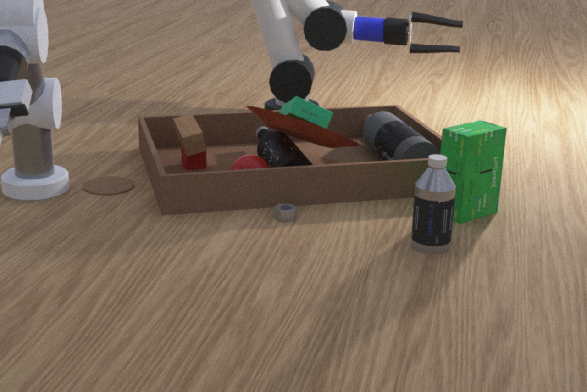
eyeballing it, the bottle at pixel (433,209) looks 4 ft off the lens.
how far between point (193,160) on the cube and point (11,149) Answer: 1.4 ft
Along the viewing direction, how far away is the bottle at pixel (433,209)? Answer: 4.9 ft
